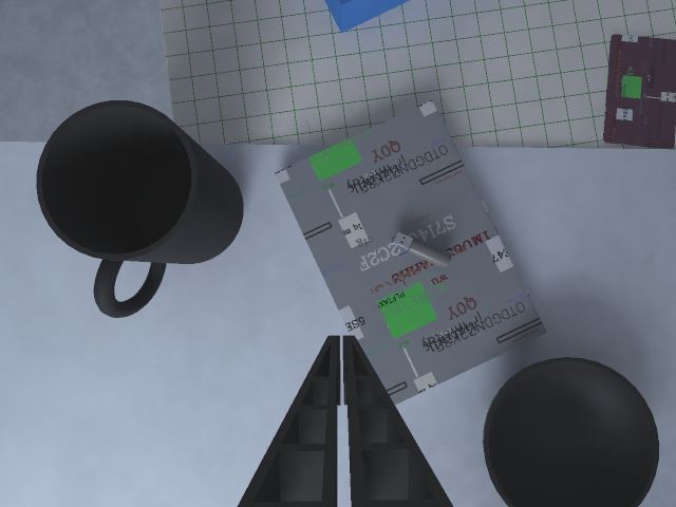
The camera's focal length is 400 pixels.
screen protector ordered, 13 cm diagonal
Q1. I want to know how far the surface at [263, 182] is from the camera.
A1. ~30 cm.

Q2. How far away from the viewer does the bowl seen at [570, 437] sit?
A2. ~29 cm.

